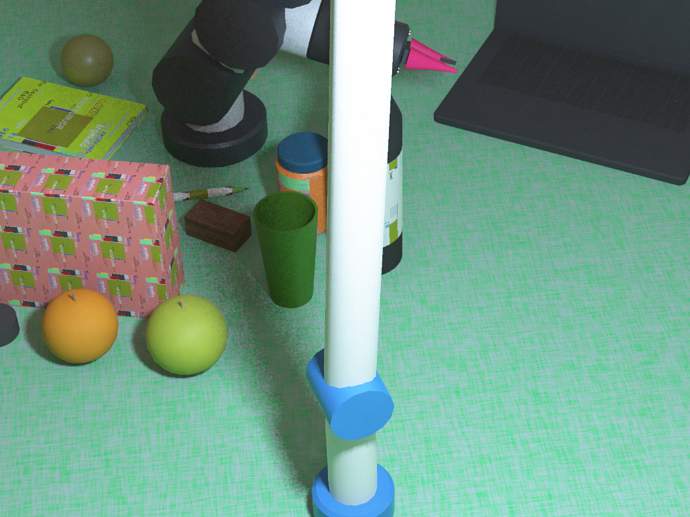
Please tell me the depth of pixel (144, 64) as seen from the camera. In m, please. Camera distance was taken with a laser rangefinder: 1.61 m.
1.61 m
